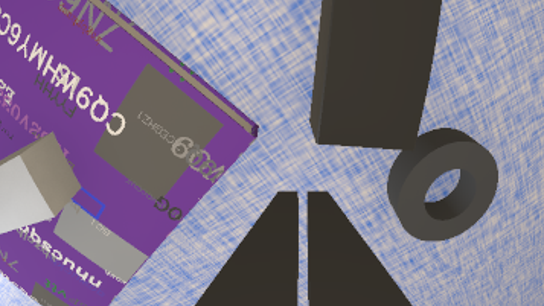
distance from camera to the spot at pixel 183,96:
13.2 cm
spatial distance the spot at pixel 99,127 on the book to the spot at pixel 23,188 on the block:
4.9 cm
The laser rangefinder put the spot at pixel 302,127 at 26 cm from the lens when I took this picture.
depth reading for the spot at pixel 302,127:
26 cm
